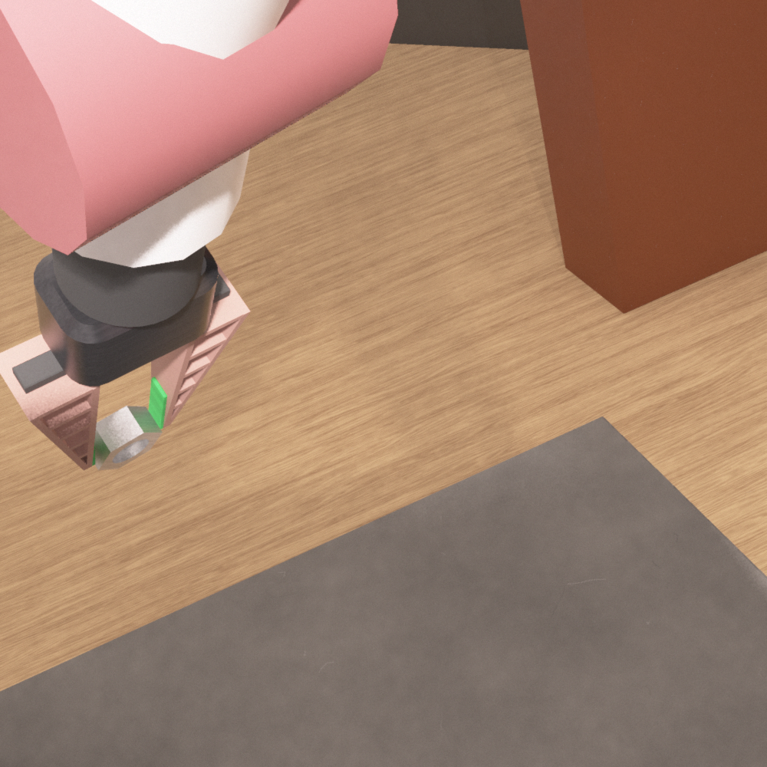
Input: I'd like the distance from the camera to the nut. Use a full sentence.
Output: The nut is at a depth of 492 mm.
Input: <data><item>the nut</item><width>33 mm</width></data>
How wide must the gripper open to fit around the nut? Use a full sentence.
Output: The width across the nut works out to 33 mm.
